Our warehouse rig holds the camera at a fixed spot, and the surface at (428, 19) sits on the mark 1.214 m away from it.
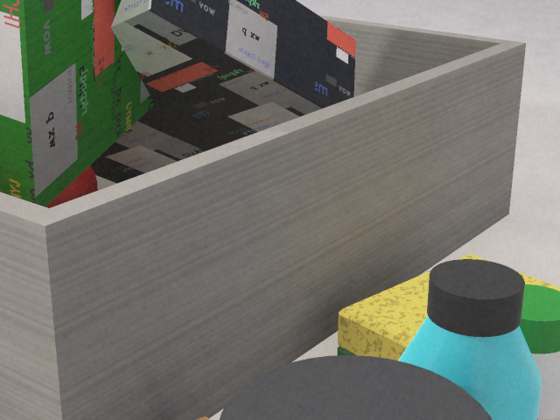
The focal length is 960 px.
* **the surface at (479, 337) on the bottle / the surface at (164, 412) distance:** 0.141 m
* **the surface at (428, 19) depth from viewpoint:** 1.214 m
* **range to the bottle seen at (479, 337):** 0.264 m
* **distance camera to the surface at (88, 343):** 0.316 m
